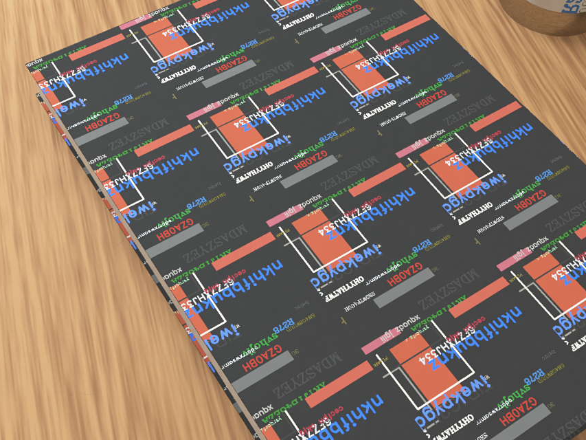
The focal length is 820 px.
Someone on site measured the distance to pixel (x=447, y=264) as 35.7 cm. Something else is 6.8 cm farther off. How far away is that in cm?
42.5 cm
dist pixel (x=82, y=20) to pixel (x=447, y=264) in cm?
About 25.4 cm
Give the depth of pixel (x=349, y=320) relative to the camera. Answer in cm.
About 34.1 cm
